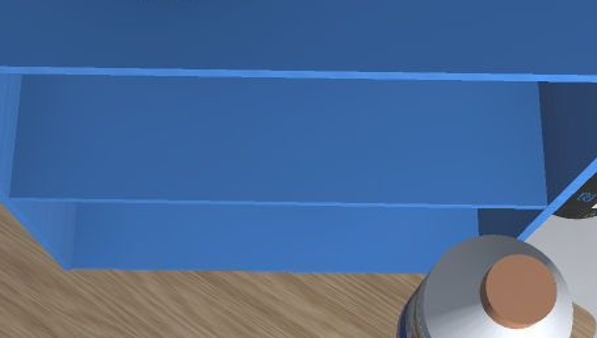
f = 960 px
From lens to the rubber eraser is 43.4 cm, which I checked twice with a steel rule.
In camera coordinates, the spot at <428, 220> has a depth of 56.1 cm.
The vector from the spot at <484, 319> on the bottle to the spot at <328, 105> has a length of 11.7 cm.
